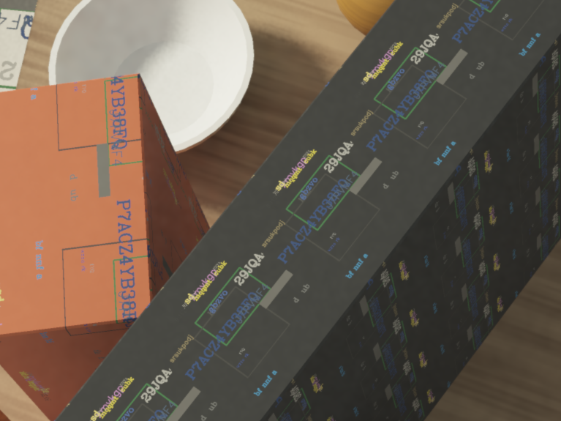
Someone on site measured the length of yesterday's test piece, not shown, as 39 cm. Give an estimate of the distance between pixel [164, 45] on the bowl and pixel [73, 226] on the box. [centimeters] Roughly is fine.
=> 23
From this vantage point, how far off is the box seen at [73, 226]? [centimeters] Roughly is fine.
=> 68
